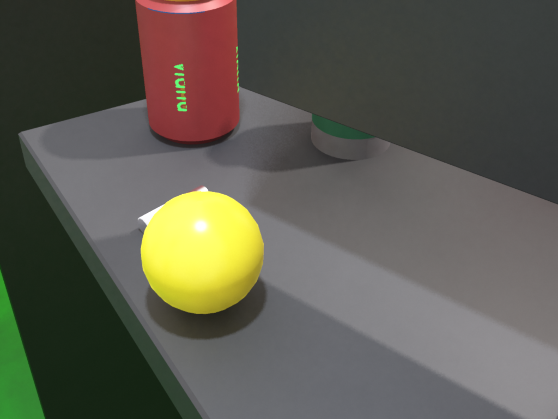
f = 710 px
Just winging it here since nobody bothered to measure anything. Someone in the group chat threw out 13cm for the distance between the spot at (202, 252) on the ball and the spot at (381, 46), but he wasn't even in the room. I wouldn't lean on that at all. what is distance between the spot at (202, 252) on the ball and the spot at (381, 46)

roughly 11.3cm

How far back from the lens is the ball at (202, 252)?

roughly 30.1cm

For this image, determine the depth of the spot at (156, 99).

roughly 44.1cm

